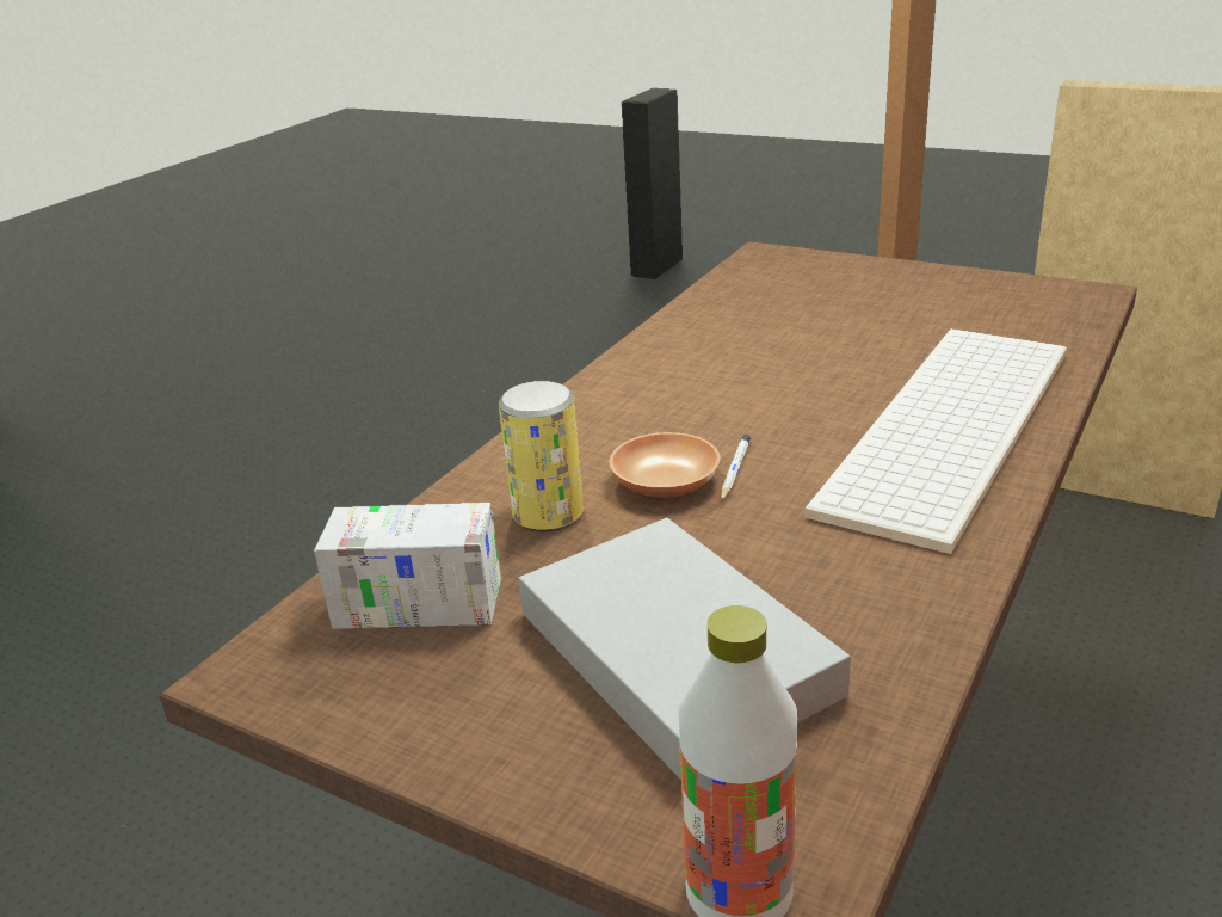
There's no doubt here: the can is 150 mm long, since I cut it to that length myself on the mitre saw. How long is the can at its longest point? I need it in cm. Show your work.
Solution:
Real size = 15.0 cm (given)
There's nothing to calculate: the length is 15.0 cm.
